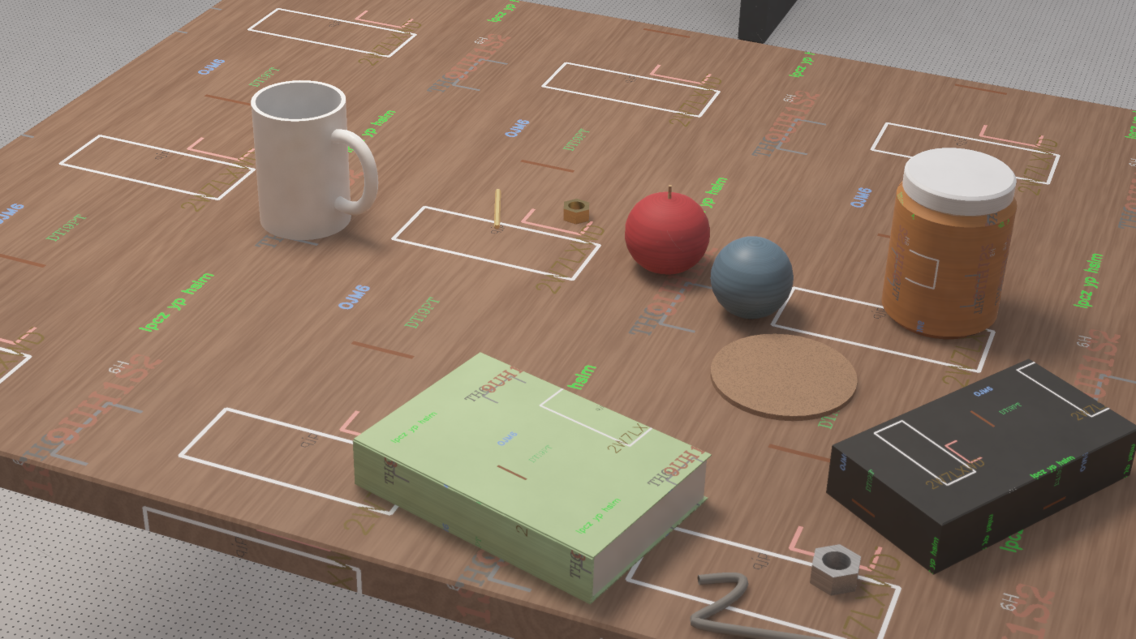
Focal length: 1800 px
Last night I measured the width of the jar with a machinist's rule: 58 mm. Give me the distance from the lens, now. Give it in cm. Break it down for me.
Physical size = 5.8 cm (as stated)
Edges: (891, 233), (1008, 253)
Size in the image = sqrt((1008 - 891)^2 + (253 - 233)^2) = 119 px
Depth = focal length * physical size / size in the image = 1800 * 5.8 / 119 = 87.7 cm
